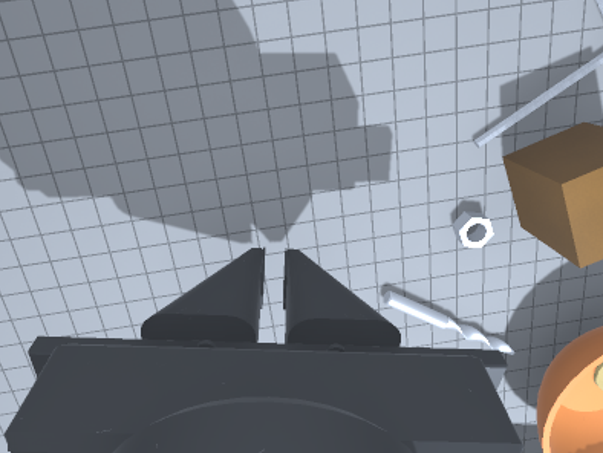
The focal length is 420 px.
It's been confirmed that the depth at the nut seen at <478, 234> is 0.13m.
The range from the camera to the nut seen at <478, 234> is 0.13m.
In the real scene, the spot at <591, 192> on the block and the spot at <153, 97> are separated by 0.111m, point to point.
